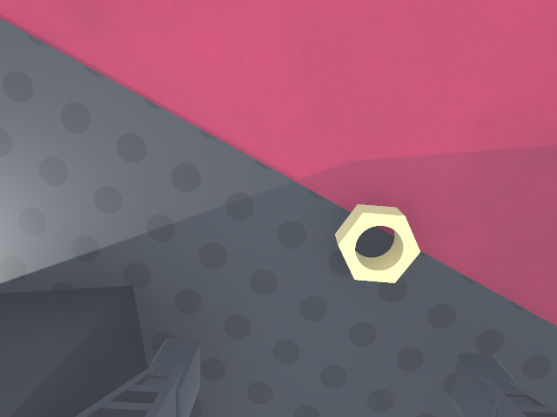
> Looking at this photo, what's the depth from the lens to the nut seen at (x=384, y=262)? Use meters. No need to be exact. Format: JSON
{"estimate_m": 0.12}
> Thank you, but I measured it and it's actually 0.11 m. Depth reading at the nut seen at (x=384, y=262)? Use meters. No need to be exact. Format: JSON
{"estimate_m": 0.11}
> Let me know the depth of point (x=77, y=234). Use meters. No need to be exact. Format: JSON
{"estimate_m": 0.12}
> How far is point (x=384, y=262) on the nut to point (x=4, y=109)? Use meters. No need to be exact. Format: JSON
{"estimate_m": 0.11}
